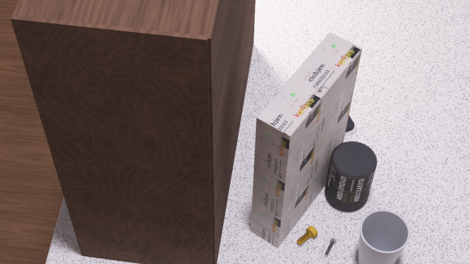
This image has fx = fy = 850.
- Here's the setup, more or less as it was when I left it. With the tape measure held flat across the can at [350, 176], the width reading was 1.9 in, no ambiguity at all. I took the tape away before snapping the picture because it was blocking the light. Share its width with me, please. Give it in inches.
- 1.9 in
